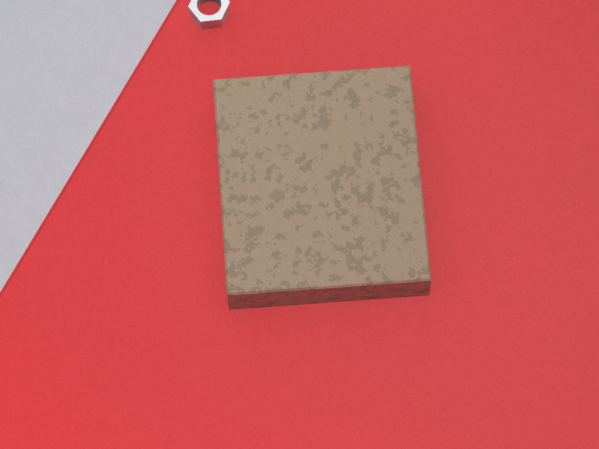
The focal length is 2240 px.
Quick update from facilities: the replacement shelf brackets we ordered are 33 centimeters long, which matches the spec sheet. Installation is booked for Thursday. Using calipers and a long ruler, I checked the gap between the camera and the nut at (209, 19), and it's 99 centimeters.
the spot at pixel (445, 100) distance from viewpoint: 98 centimeters
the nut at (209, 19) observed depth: 99 centimeters
